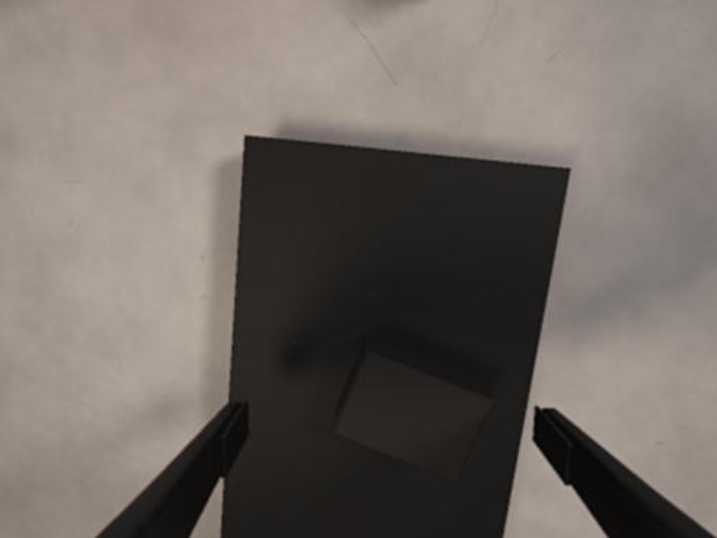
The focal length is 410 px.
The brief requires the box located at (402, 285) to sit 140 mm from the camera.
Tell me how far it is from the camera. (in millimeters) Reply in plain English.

The depth of the box located at (402, 285) is 183 mm.

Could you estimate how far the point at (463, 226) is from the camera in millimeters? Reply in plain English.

Along the camera's viewing axis, the point at (463, 226) is 177 mm out.

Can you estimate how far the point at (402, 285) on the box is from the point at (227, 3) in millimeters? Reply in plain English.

From the point at (402, 285) on the box to the point at (227, 3) it is 160 mm.

